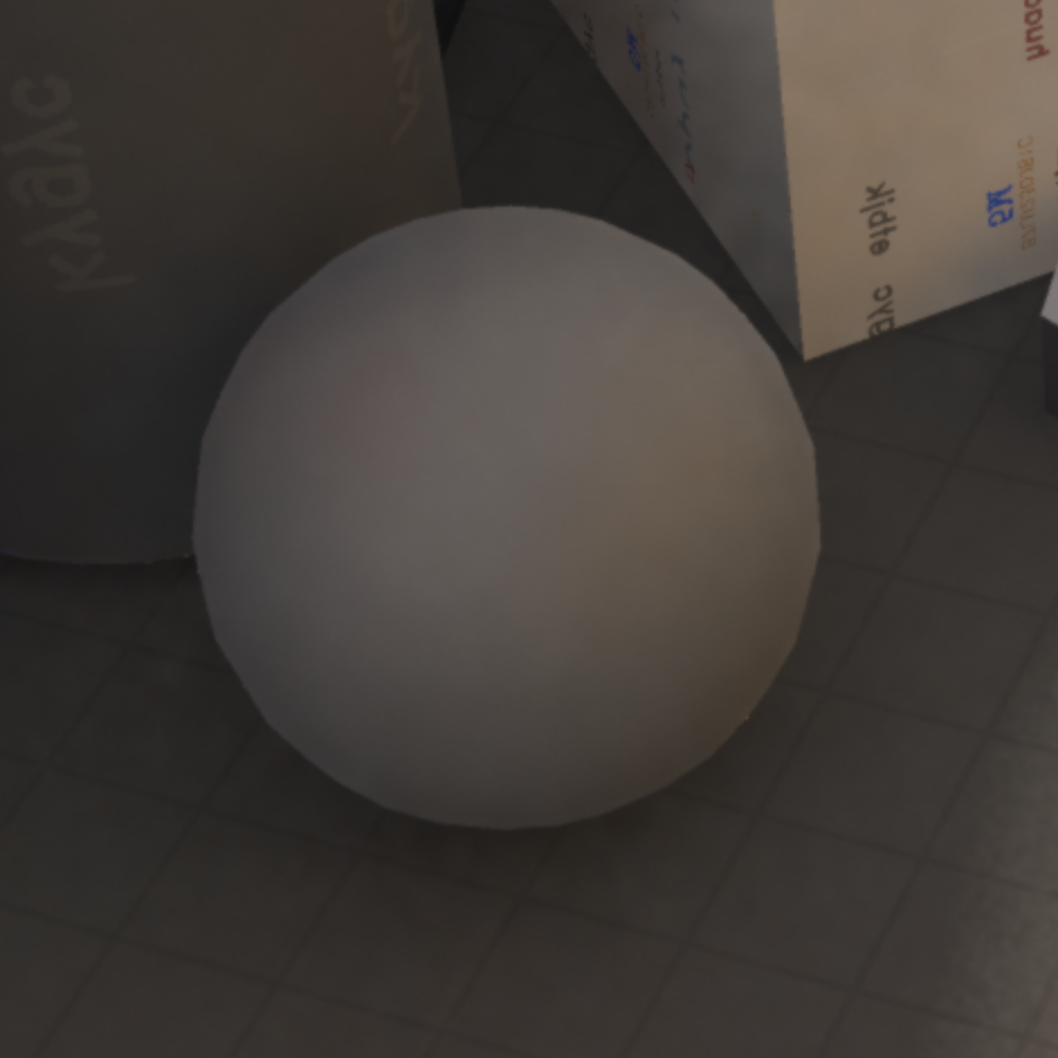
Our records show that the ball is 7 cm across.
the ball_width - 7 cm
